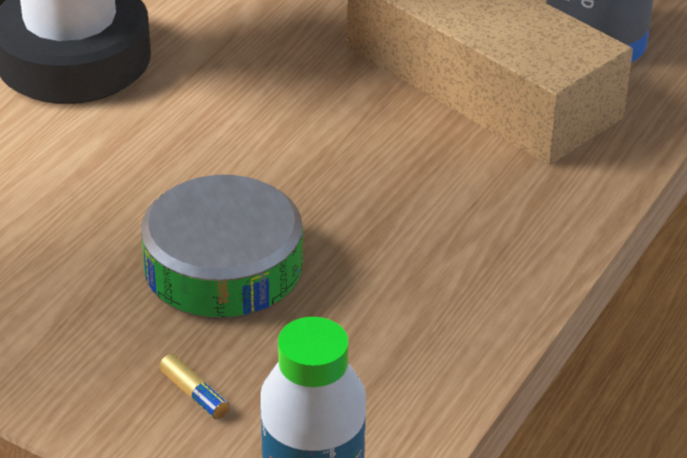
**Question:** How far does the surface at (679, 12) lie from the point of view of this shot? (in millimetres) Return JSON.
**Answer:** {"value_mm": 1167}

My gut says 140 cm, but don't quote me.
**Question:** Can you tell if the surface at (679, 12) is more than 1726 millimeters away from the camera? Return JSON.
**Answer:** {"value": false}

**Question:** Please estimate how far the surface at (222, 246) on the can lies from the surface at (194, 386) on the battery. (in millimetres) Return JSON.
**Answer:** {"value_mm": 81}

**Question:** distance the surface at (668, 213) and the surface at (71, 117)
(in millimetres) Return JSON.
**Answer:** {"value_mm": 355}

